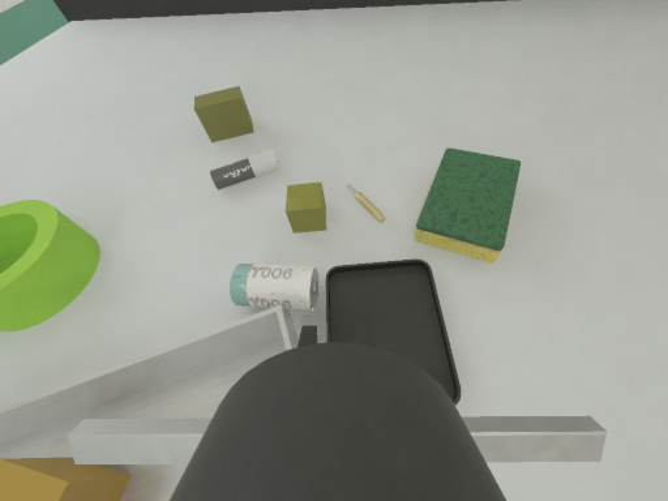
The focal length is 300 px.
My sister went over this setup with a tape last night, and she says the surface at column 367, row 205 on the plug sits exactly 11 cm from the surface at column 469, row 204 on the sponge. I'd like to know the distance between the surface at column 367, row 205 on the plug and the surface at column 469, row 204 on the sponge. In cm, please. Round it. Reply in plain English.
Going straight from the surface at column 367, row 205 on the plug to the surface at column 469, row 204 on the sponge covers 11 cm.
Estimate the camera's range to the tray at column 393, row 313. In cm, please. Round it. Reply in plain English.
The depth of the tray at column 393, row 313 is 28 cm.
